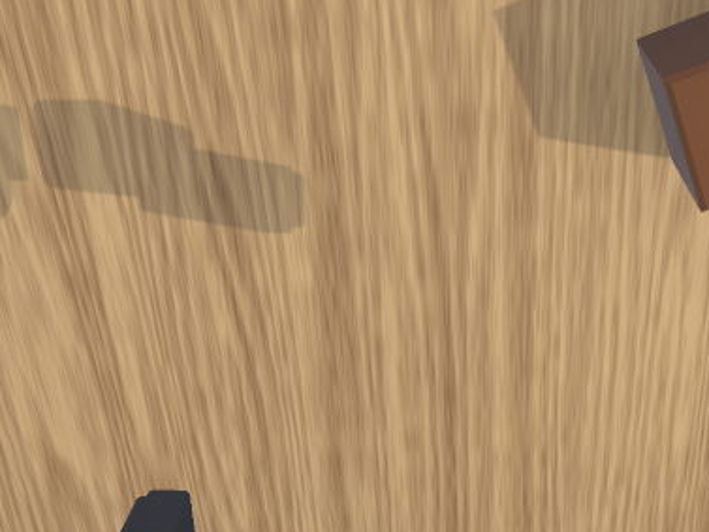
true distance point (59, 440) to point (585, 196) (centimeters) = 14.3
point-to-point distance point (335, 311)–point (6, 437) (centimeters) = 9.3
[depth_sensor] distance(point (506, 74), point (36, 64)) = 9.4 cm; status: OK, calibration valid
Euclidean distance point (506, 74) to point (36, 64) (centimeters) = 9.4
